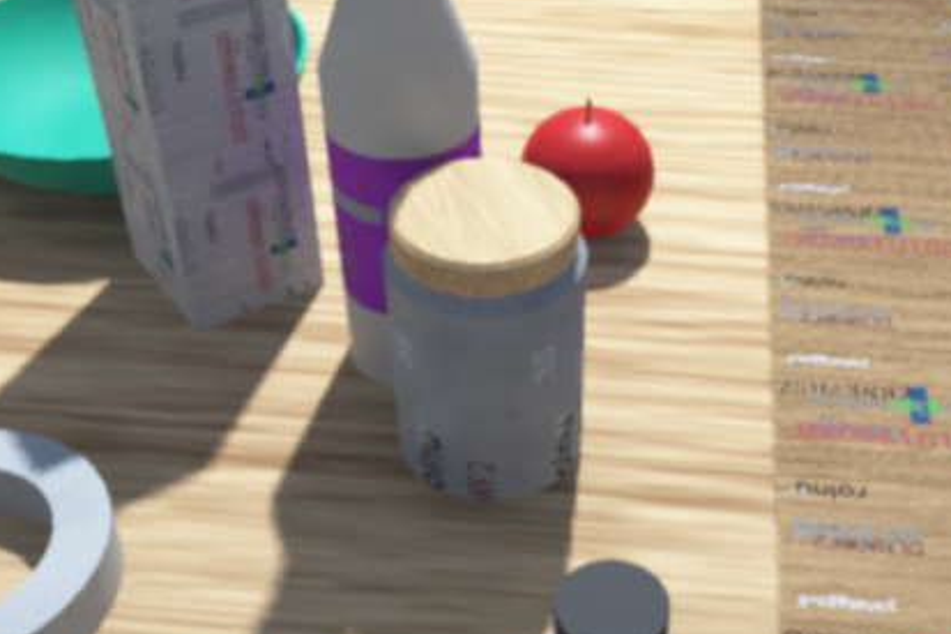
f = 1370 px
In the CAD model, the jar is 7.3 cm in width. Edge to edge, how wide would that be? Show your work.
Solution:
True size: about 7.3 cm, as given
So the width is 7.3 cm.
